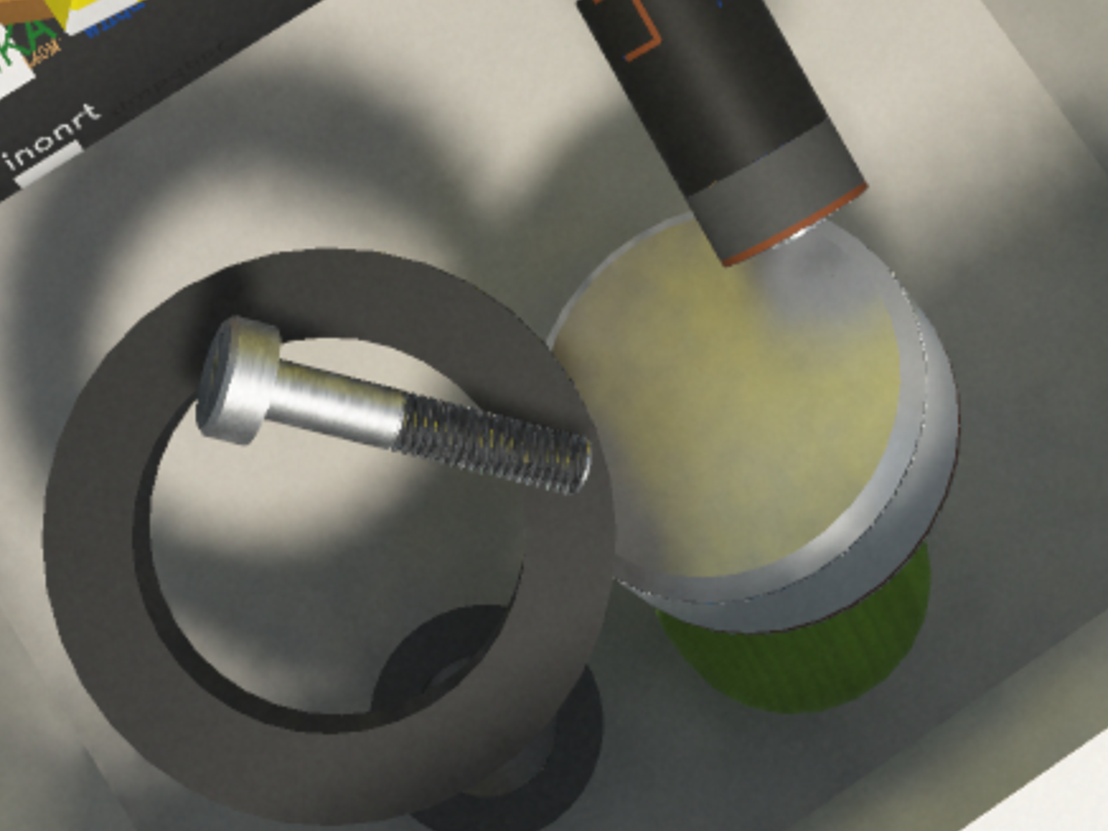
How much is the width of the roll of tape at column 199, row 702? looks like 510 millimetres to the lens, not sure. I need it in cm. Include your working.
Distance from the camera ≈ 53.5 cm
Edge pixels: (72, 665), (586, 408)
Apparent size = √((586 − 72)² + (665 − 408)²) = 575 px
Focal length ≈ 2770 px
Physical size = distance from the camera × apparent size / focal length = 53.5 × 575 / 2770 = 11.1 cm
